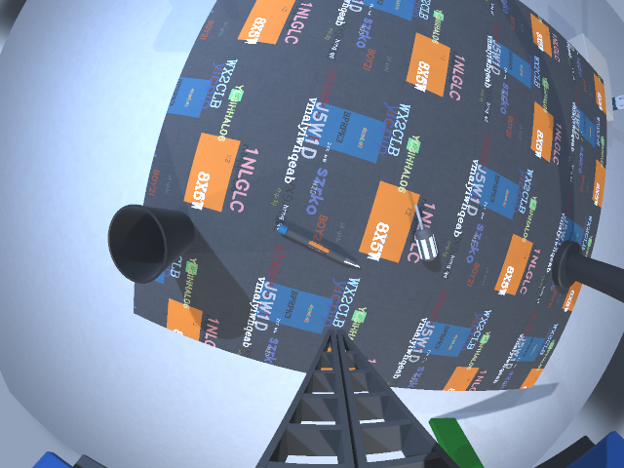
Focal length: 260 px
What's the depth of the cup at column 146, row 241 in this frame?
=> 28.5 cm
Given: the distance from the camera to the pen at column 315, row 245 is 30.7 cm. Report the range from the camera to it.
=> 30.7 cm
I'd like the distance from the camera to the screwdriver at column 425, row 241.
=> 29.5 cm
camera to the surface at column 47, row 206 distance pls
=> 122.6 cm
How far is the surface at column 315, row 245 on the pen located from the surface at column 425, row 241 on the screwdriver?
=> 13.4 cm
